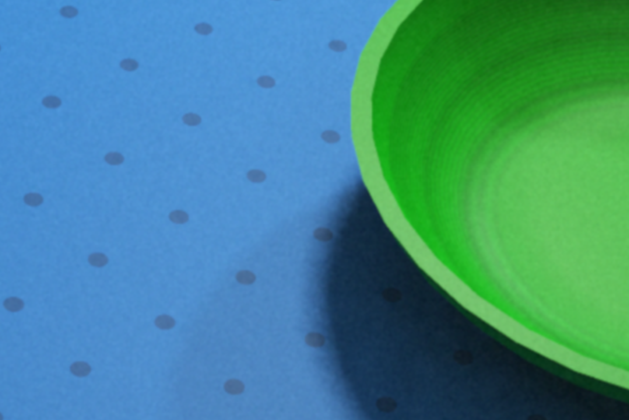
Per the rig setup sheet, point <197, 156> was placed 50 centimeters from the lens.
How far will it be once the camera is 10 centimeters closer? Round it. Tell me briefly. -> It works out to 40 centimeters.
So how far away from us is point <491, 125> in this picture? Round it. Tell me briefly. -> The z-distance from the camera to point <491, 125> is 50 centimeters.
